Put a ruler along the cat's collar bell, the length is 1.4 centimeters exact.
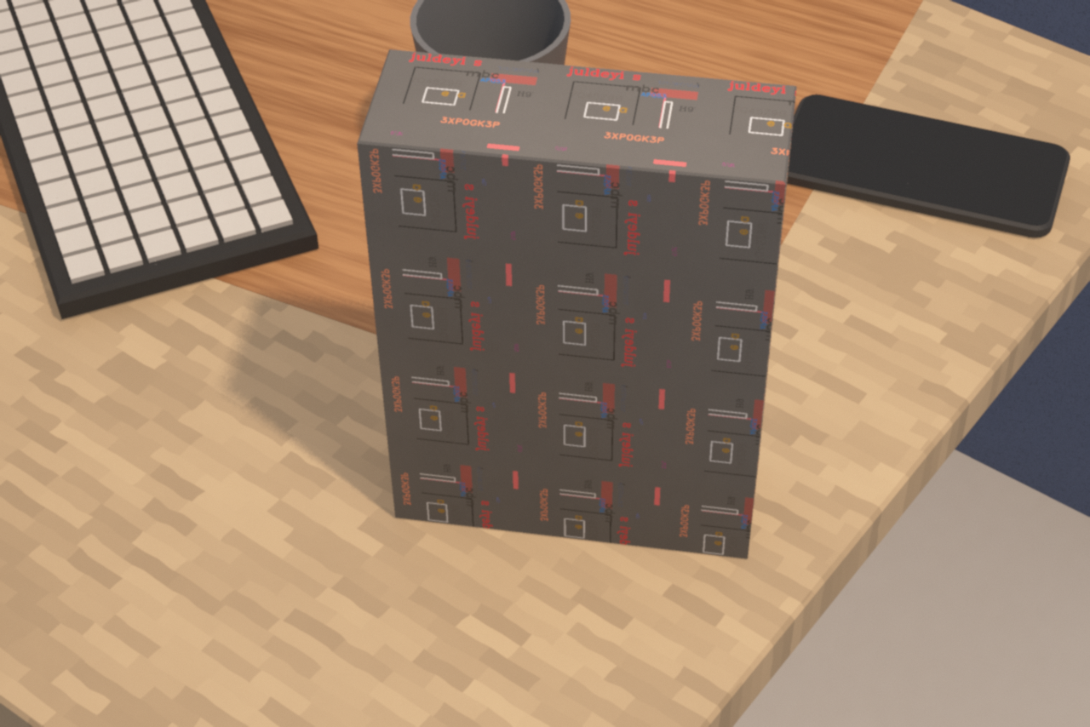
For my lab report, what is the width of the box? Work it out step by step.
Distance ~ 77.2 cm
Endpoints: (371, 281), (773, 322)
Size in pixels = sqrt((773 - 371)**2 + (322 - 281)**2) = 404 px
Focal length ~ 2010 px
Actual size = distance * size in pixels / focal length = 77.2 * 404 / 2010 = 15.5 cm
